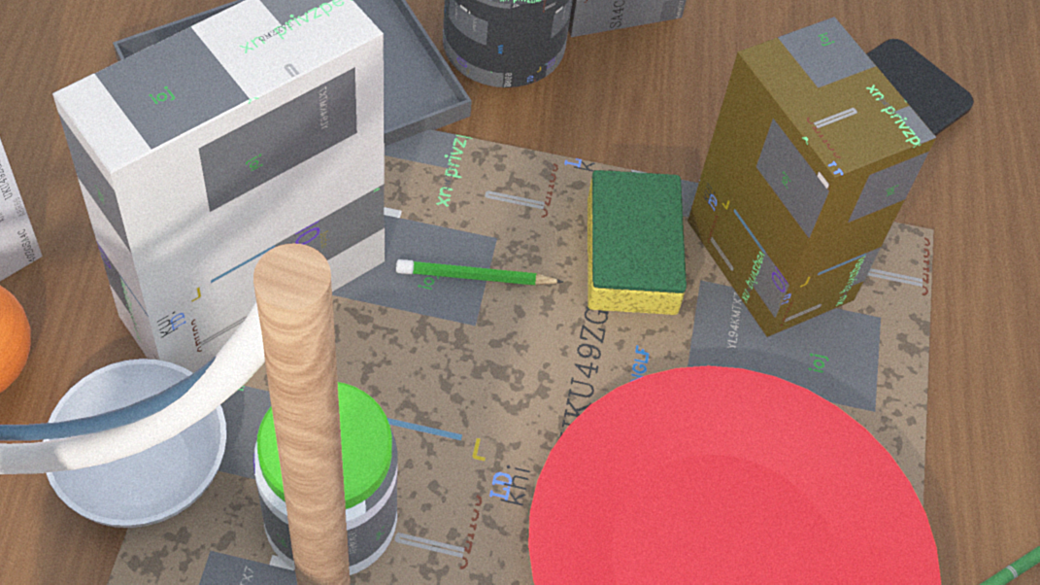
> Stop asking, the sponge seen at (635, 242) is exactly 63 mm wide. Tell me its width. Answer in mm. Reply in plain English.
The sponge seen at (635, 242) measures 63 mm across.
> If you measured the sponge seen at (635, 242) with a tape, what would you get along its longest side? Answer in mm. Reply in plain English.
The true length of the sponge seen at (635, 242), not its pixel size, is 97 mm.
